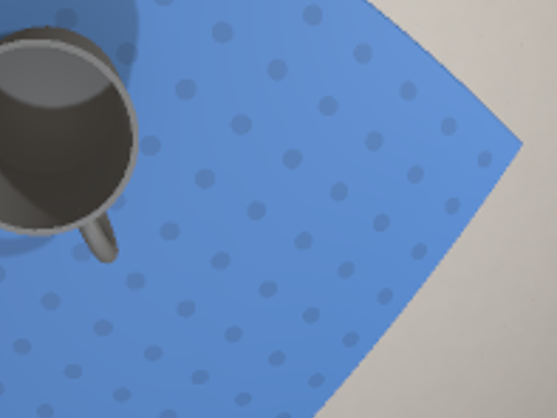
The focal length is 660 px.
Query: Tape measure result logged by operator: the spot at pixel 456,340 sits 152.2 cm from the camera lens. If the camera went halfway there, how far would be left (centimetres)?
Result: 76.1 cm
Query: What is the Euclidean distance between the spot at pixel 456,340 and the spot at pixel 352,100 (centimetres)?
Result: ~123.9 cm
